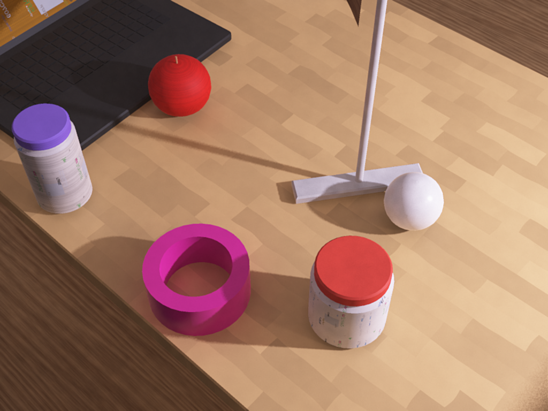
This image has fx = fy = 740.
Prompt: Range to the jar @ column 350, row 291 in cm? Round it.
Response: 70 cm

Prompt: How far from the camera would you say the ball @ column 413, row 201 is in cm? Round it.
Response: 81 cm

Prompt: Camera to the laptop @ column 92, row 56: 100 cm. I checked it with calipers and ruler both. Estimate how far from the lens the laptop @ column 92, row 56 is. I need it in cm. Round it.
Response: 100 cm

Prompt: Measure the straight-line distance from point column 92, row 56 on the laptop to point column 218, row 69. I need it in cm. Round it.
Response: 17 cm

